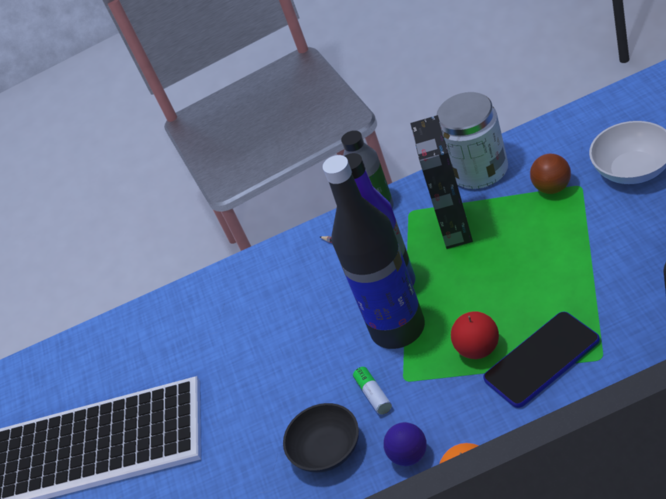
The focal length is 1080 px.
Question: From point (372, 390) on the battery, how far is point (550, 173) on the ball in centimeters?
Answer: 40 cm

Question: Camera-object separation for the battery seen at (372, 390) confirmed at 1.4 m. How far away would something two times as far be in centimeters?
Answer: 280 cm

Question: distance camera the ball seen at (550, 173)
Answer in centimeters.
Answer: 153.6 cm

